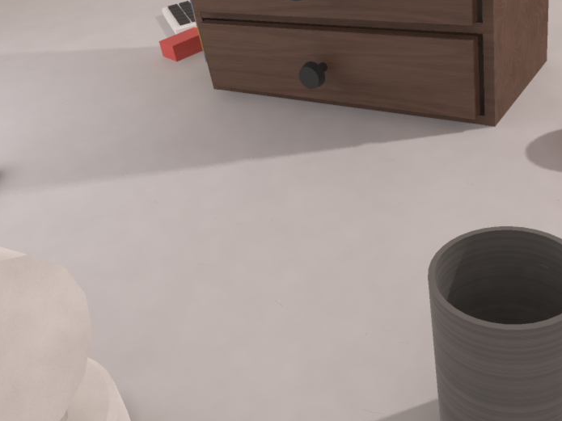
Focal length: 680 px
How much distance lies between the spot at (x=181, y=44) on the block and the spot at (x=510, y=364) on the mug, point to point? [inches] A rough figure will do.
29 inches

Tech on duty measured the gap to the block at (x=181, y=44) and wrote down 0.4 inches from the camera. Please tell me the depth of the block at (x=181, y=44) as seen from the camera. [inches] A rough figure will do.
Roughly 36 inches. The 0.4 inches figure must have the wrong number or unit.

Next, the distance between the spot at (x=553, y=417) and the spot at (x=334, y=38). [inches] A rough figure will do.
18 inches

